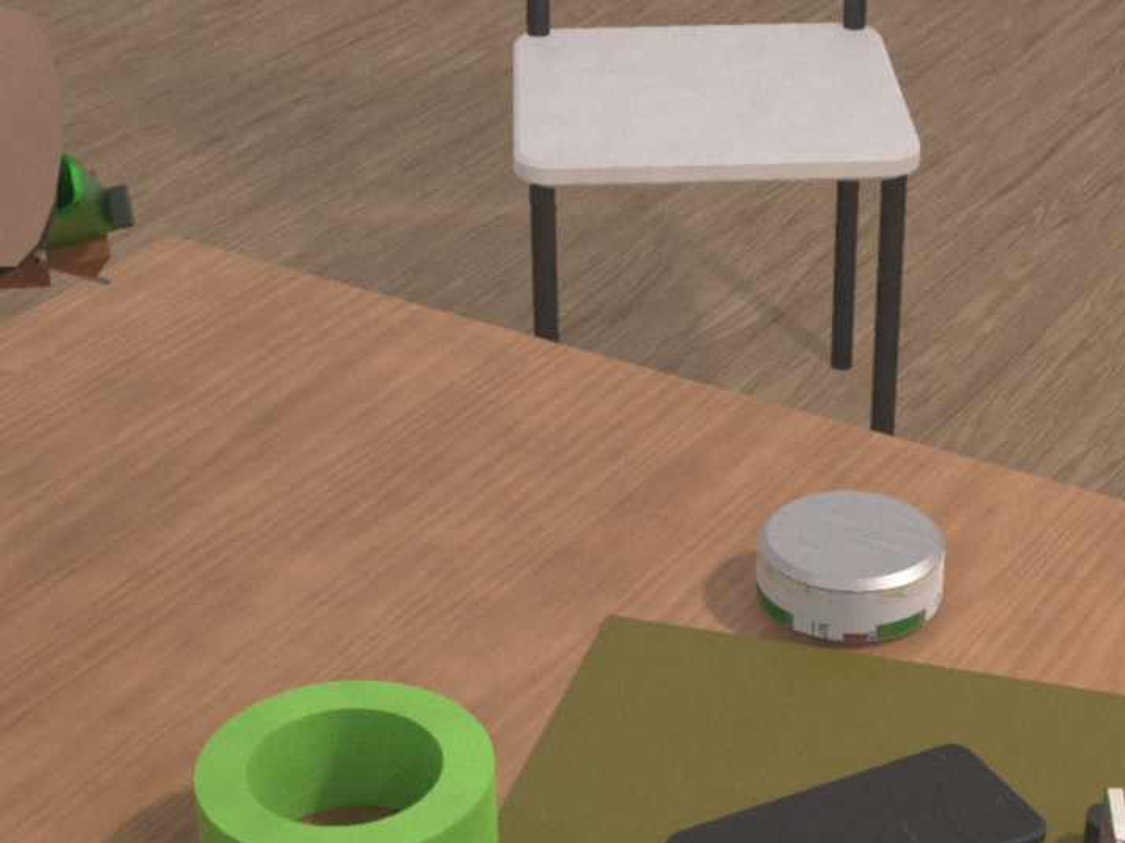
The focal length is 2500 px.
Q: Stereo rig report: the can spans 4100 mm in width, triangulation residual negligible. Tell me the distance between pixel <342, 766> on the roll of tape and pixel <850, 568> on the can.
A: approximately 249 mm
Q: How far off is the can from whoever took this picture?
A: approximately 1111 mm
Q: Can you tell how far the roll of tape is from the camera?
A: approximately 1009 mm
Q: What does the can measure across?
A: Roughly 83 mm. The 4100 mm figure must have the wrong number or unit.
